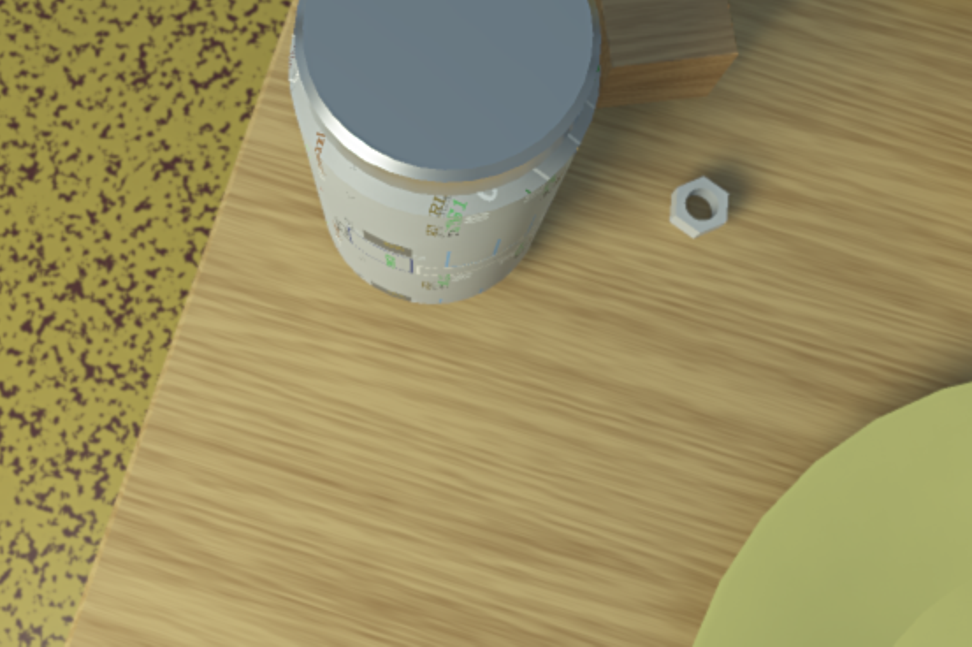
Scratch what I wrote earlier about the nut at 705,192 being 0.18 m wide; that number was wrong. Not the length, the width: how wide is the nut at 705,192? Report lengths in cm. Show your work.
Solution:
Depth ≈ 36.8 cm
Endpoints: (670, 219), (726, 195)
Span in the image = sqrt((726 - 670)^2 + (219 - 195)^2) = 61 px
Focal length ≈ 1160 px
Actual span = depth * span in the image / focal length = 36.8 * 61 / 1160 = 1.9 cm
